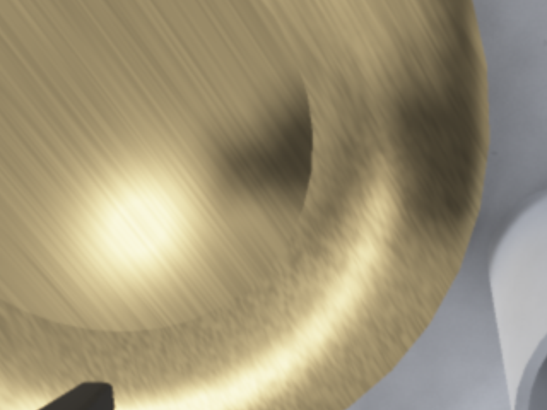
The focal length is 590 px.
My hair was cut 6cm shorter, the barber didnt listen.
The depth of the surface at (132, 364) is 22cm.
